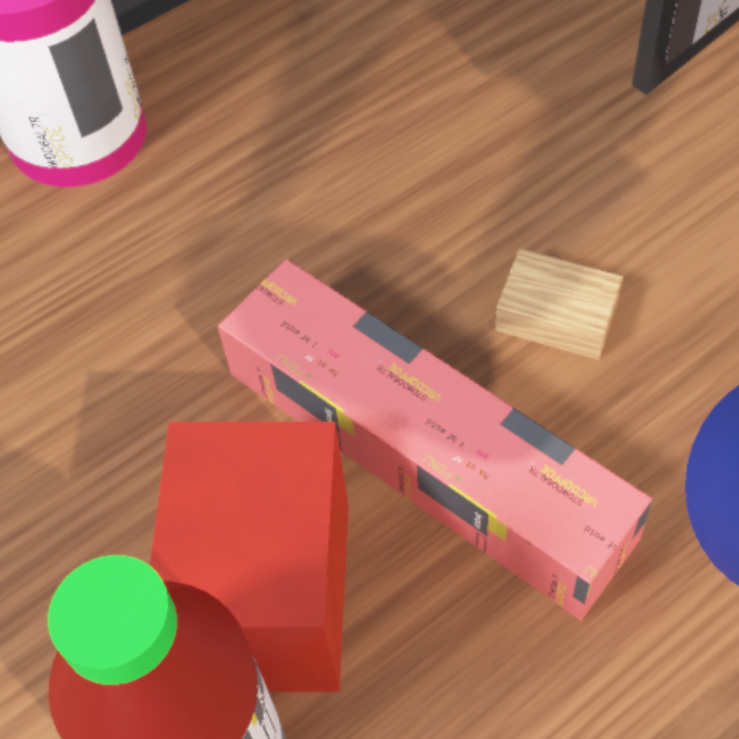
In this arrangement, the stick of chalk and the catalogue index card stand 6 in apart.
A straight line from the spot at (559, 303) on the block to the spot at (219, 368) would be 6 in long.
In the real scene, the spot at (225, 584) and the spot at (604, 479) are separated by 6 in, point to point.
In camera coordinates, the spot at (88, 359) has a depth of 23 in.
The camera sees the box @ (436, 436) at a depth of 20 in.
